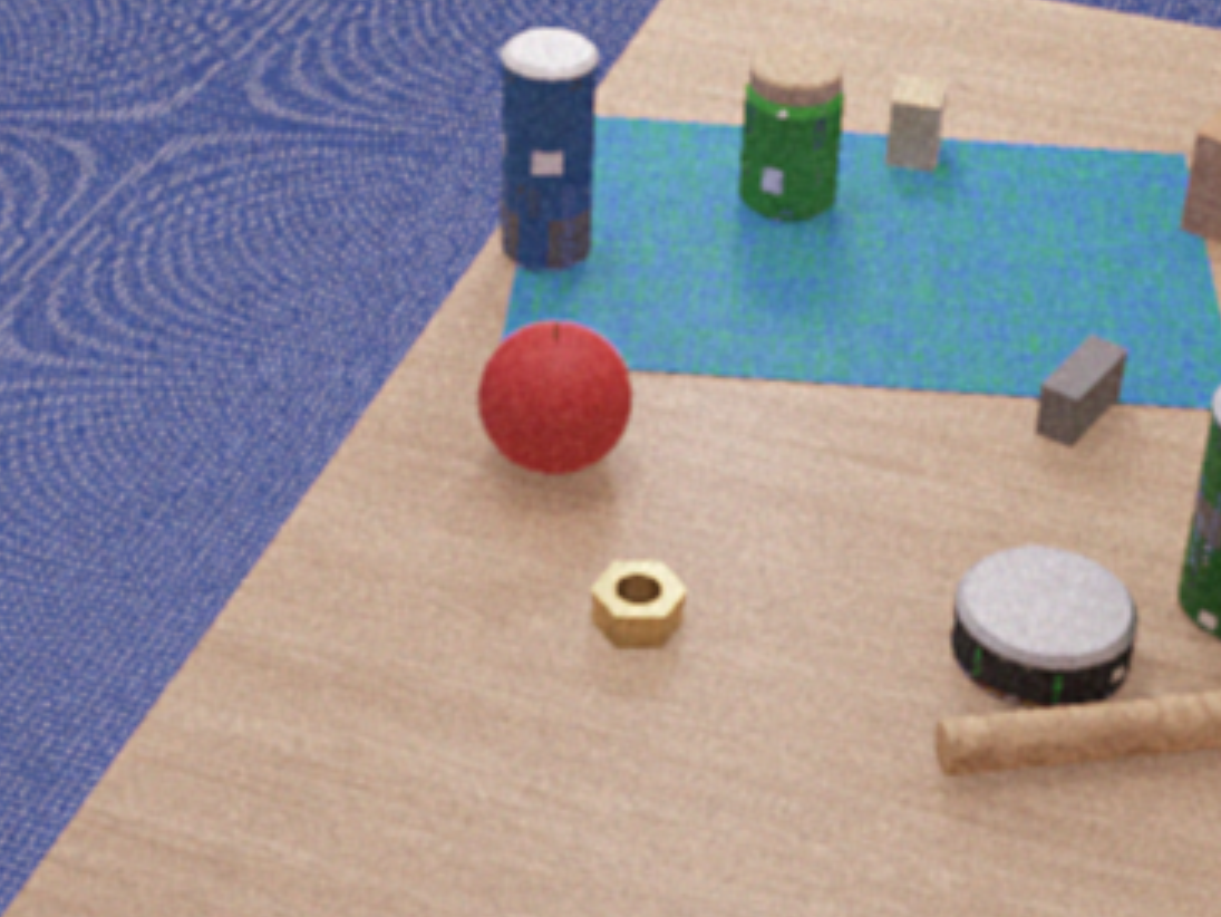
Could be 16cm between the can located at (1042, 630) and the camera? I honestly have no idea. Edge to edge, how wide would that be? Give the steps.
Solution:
Distance from the camera ≈ 116.8 cm
Opposite edges: (951, 629), (1135, 629)
Size in the image = 1135 − 951 = 184 px
Focal length ≈ 2540 px
Physical size = distance from the camera × size in the image ÷ focal length = 116.8 × 184 ÷ 2540 = 8.5 cm
